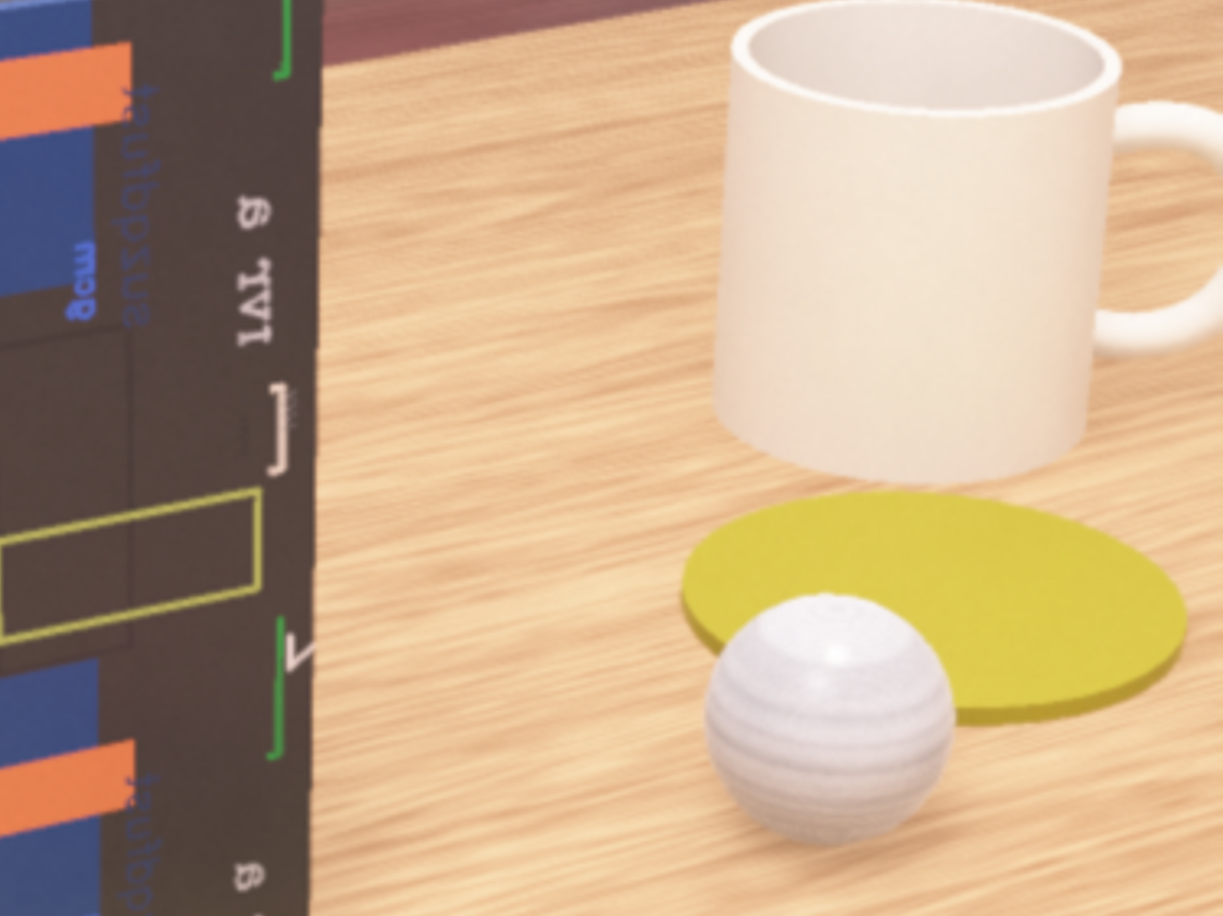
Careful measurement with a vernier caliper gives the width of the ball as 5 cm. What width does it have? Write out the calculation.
Real size = 5.0 cm (given)
Answer: 5.0 cm
